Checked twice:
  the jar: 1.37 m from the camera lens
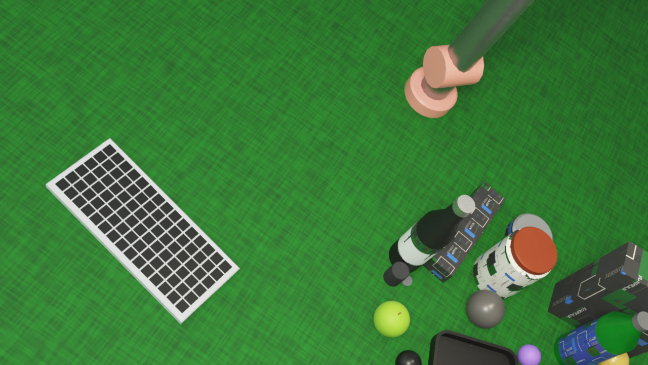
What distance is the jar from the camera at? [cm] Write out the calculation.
Depth = 137.0 cm, as given
There's nothing to calculate: the depth is 137.0 cm.
